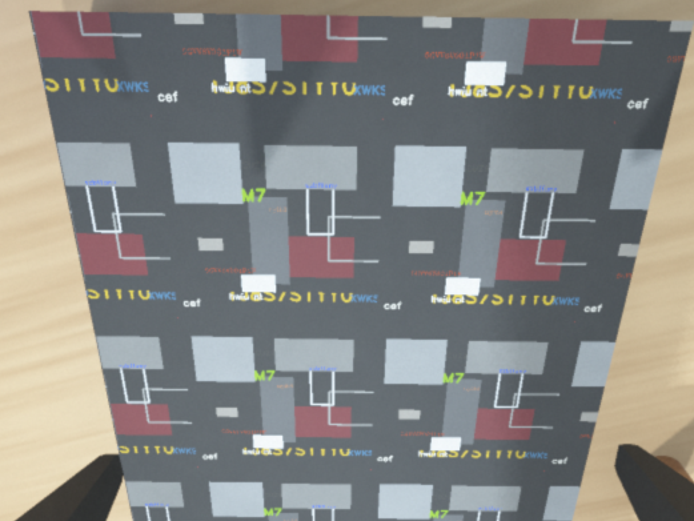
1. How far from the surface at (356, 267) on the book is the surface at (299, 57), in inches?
2.4 in
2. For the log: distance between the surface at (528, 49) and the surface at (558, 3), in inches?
1.6 in
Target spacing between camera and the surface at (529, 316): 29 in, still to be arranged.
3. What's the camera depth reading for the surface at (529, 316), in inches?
6.6 in
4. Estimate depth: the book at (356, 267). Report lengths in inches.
6.3 in
